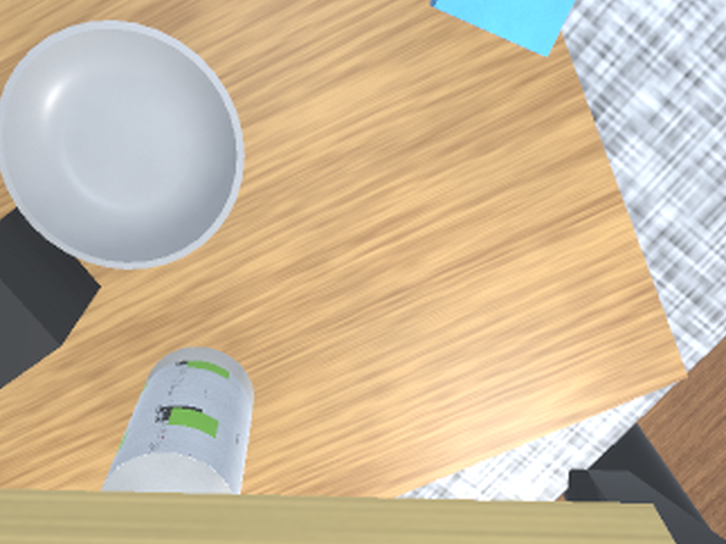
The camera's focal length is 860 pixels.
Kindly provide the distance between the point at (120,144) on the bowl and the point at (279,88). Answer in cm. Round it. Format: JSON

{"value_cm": 7}

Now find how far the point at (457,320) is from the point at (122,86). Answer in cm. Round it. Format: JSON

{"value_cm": 18}

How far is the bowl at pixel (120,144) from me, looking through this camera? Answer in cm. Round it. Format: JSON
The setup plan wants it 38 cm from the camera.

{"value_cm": 36}

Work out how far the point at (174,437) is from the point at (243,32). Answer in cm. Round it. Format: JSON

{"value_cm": 16}

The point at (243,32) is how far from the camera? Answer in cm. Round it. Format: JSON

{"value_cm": 35}

